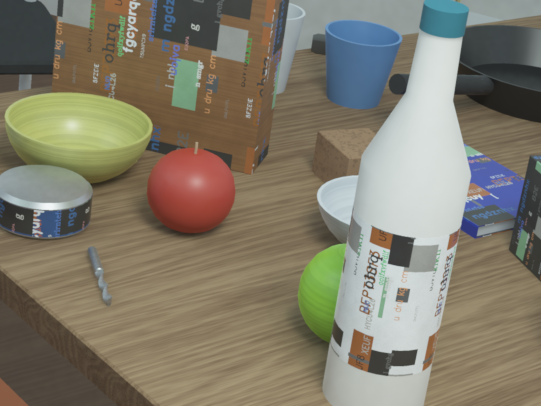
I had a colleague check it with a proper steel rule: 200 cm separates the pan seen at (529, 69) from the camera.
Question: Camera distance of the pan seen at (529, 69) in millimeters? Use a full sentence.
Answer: In camera coordinates, the pan seen at (529, 69) has a depth of 2000 millimeters.

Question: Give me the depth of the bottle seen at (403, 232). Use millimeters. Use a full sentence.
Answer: The bottle seen at (403, 232) has a depth from the camera of 1083 millimeters.

